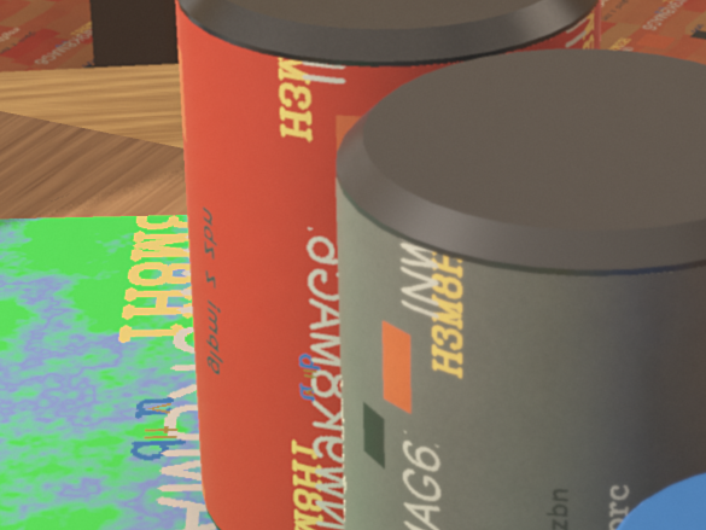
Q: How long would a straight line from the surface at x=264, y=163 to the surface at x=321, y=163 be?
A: A straight line from the surface at x=264, y=163 to the surface at x=321, y=163 would be 1.1 centimetres long.
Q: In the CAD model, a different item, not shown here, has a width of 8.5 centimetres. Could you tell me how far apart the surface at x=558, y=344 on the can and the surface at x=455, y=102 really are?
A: The straight-line distance between the surface at x=558, y=344 on the can and the surface at x=455, y=102 is 5.3 centimetres.
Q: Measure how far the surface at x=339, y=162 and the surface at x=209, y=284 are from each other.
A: A straight line from the surface at x=339, y=162 to the surface at x=209, y=284 would be 8.2 centimetres long.
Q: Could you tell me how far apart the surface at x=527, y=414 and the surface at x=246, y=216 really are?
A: The Euclidean distance from the surface at x=527, y=414 to the surface at x=246, y=216 measures 9.4 centimetres.
